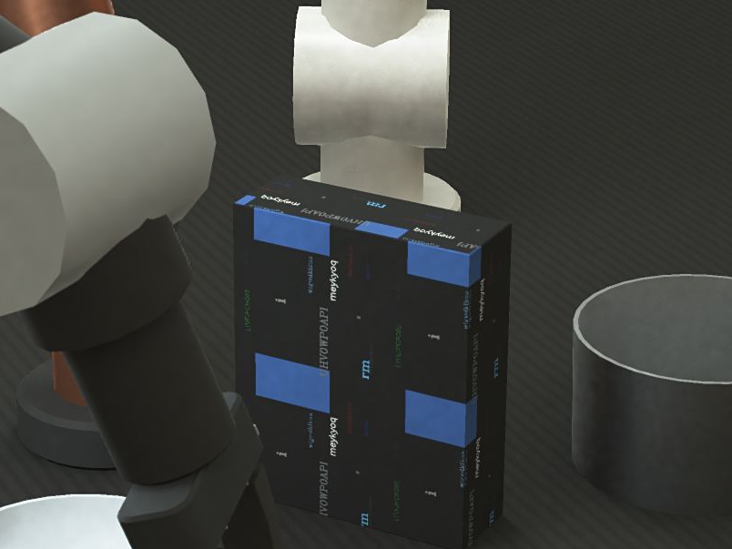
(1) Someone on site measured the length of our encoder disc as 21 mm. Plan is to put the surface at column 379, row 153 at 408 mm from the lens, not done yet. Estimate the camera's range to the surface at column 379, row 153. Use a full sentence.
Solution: The depth at the surface at column 379, row 153 is 2036 mm.
